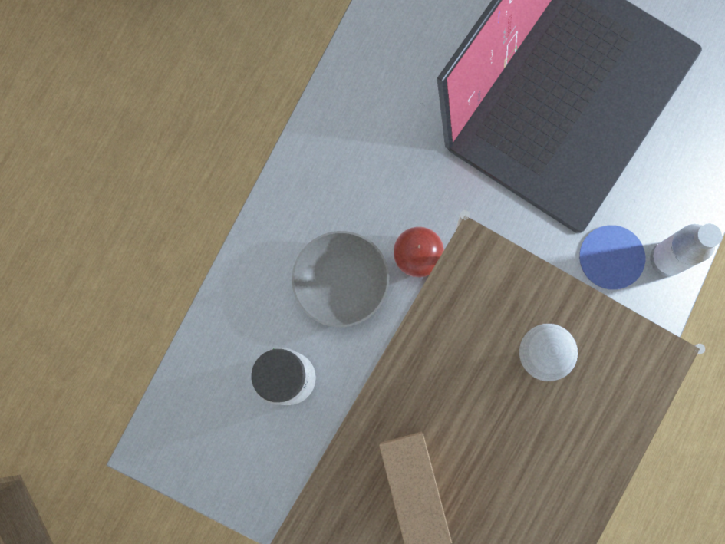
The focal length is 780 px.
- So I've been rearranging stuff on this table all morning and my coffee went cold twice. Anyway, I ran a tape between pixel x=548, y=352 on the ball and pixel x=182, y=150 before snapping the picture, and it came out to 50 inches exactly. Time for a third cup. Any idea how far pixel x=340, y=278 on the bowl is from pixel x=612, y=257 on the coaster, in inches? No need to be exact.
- 13 inches
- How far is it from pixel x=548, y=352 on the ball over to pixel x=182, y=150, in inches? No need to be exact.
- 50 inches, as you mentioned.
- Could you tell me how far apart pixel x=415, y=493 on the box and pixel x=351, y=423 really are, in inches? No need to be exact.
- 4 inches
